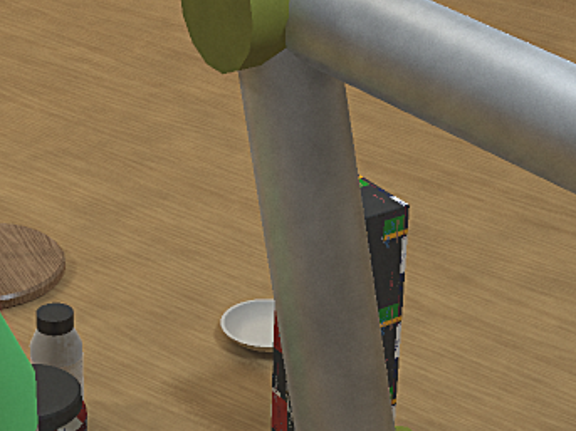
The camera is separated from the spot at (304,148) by 109.9 centimetres.
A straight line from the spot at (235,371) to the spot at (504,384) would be 22.8 centimetres long.
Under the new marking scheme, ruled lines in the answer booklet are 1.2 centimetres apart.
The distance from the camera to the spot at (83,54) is 215.1 centimetres.
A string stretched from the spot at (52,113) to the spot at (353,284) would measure 93.6 centimetres.
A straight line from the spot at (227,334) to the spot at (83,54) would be 70.6 centimetres long.
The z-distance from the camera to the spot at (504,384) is 151.2 centimetres.
